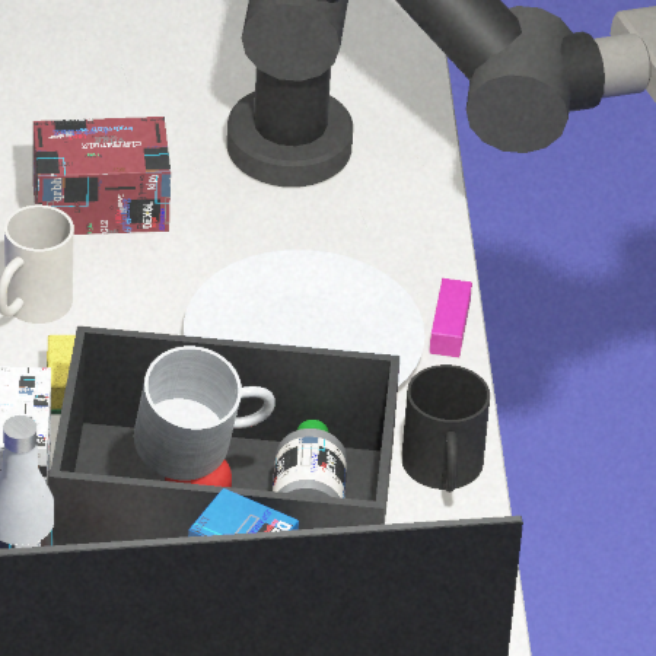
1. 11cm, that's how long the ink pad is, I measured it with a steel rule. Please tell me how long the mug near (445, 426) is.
12cm
